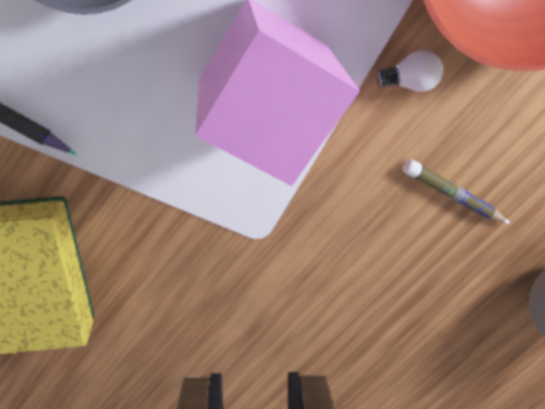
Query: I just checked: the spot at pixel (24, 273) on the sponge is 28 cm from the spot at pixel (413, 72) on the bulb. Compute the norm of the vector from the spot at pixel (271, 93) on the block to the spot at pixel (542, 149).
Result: 23 cm
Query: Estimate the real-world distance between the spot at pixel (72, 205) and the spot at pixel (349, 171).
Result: It comes to 19 cm.
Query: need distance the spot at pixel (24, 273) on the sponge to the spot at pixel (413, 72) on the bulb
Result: According to the information above, 28 cm.
